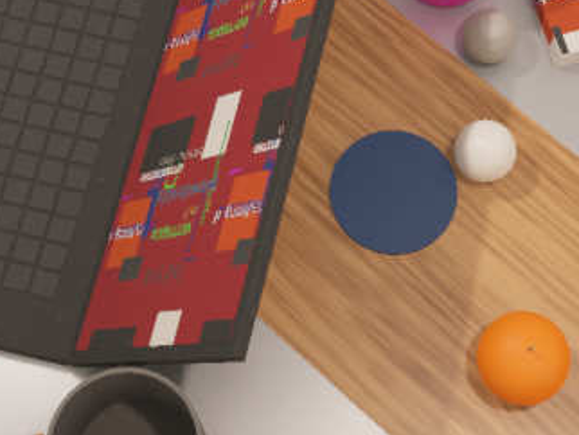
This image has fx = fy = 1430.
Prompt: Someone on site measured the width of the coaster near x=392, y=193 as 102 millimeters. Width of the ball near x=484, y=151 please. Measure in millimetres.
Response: 48

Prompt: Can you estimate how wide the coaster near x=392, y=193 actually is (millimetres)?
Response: 102

